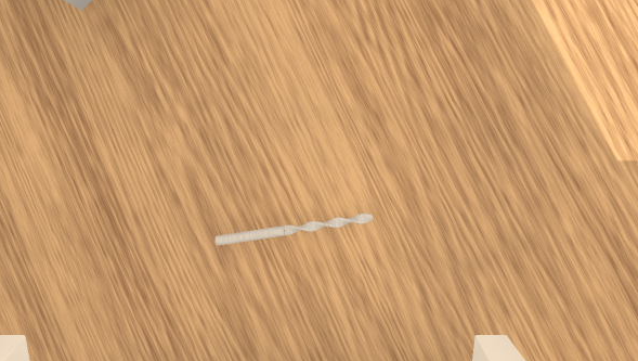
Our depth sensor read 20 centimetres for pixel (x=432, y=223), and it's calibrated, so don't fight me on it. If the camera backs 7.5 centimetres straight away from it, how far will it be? 27.5 centimetres.
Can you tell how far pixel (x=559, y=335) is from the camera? Around 19.6 centimetres.
